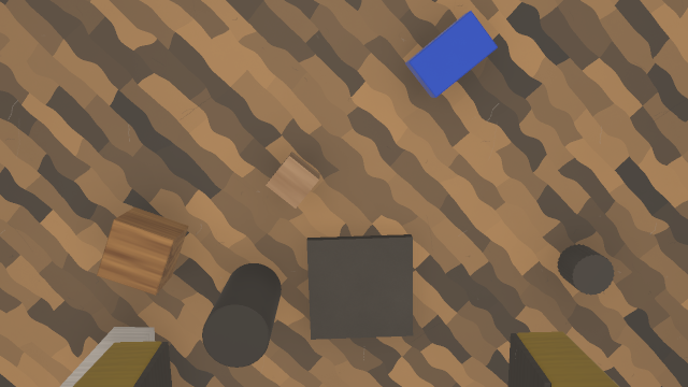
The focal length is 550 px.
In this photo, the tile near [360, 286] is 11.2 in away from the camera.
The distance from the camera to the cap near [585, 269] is 10.7 in.
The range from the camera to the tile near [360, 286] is 11.2 in.
